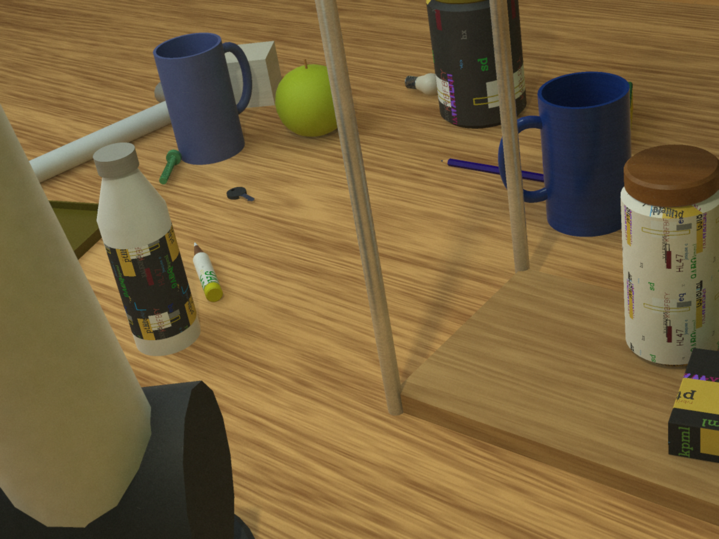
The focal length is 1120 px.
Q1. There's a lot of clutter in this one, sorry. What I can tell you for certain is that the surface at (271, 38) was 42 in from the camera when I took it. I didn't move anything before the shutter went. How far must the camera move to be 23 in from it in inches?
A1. 19 in

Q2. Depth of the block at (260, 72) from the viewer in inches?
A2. around 35.9 in

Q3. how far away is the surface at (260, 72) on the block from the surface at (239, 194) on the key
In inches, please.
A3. around 6.4 in

